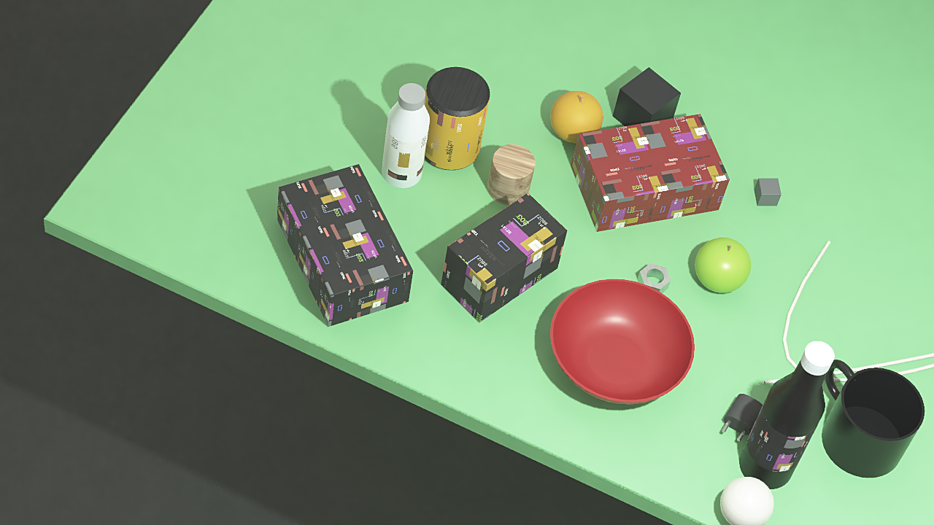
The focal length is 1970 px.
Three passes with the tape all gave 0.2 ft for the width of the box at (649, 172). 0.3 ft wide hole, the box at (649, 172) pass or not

Yes.

